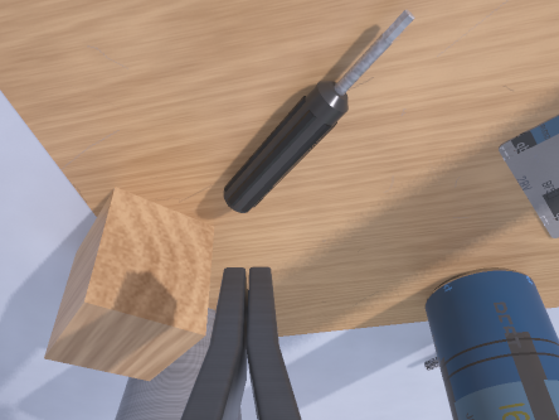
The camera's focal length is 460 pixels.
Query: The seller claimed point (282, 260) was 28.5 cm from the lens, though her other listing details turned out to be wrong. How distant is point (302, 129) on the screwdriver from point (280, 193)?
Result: 5.3 cm.
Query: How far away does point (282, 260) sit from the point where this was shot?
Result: 26.2 cm.
